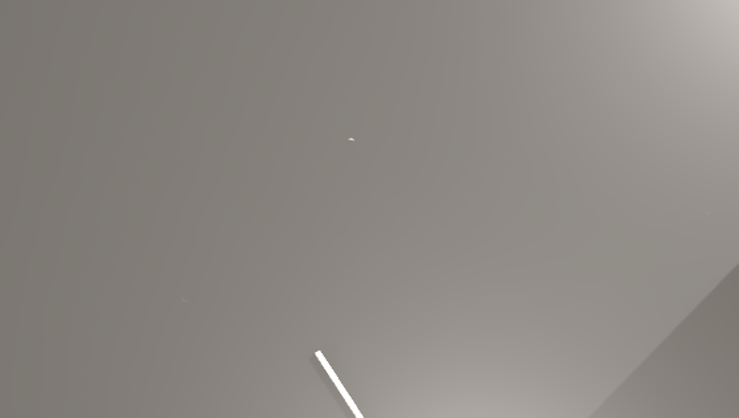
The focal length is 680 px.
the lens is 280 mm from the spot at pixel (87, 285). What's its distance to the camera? 280 mm
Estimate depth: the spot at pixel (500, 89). Around 271 mm
